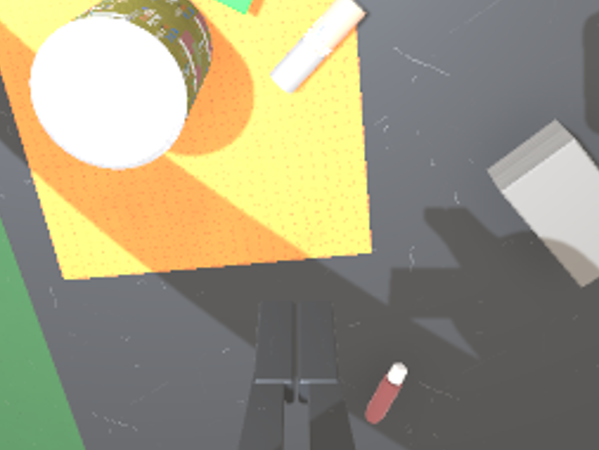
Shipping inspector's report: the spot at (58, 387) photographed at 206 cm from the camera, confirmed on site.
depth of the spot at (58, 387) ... 206 cm
